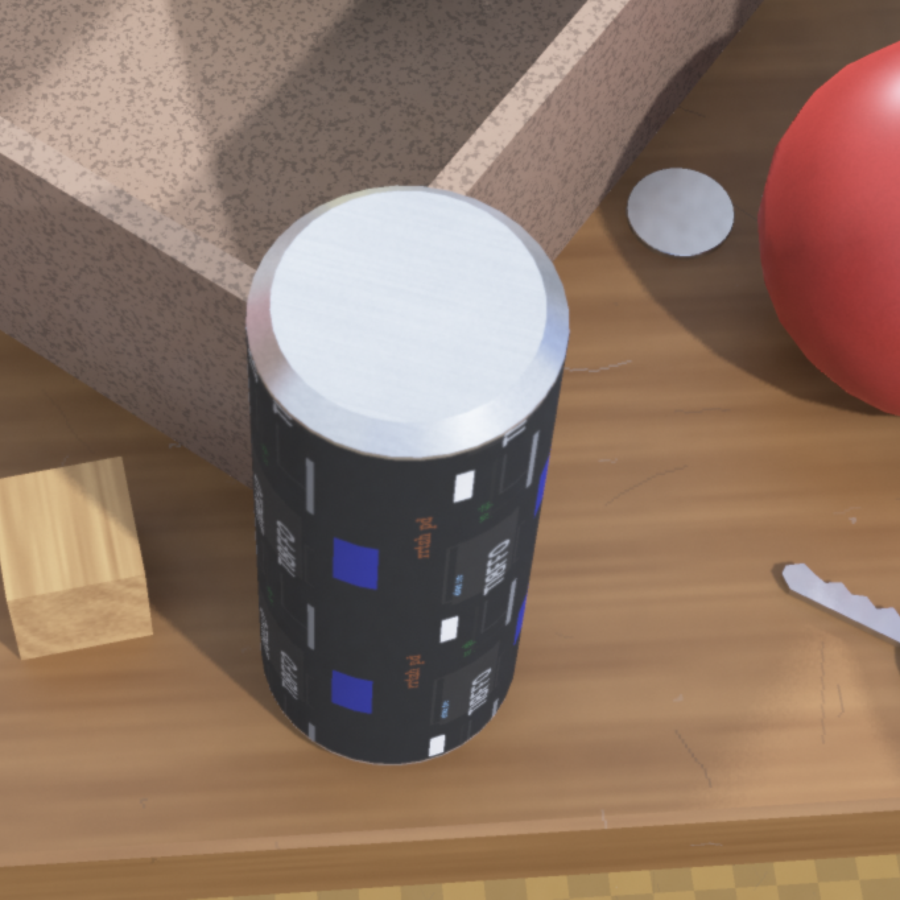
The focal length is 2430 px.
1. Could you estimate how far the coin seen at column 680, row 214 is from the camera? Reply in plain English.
Relative to the camera, the coin seen at column 680, row 214 sits at a depth of 56.7 cm.
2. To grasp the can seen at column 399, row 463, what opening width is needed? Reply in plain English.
Width-wise, the can seen at column 399, row 463 comes in at 5.1 cm.
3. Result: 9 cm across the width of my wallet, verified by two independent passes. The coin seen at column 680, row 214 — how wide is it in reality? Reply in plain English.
The width across the coin seen at column 680, row 214 works out to 2.5 cm.
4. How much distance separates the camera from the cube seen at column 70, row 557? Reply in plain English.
The range from the camera to the cube seen at column 70, row 557 is 48.9 cm.
